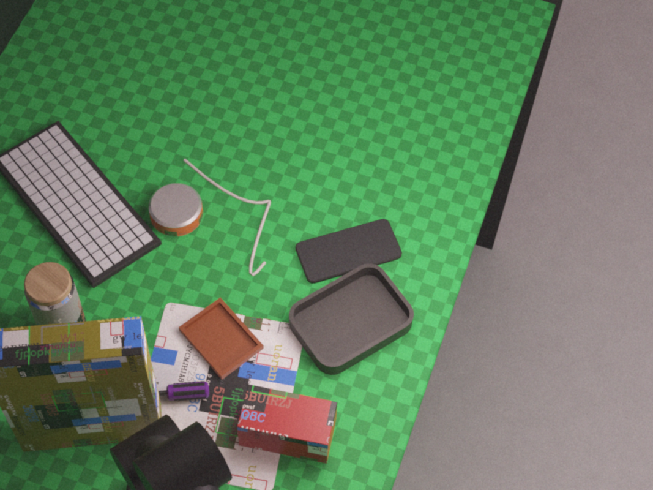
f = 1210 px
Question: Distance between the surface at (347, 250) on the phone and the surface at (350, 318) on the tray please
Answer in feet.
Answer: 0.4 feet

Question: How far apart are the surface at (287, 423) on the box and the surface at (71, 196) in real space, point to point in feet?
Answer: 1.8 feet

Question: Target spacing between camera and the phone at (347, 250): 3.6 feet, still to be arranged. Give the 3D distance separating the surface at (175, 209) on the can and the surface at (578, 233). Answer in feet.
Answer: 4.5 feet

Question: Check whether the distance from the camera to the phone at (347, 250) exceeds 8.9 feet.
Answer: No

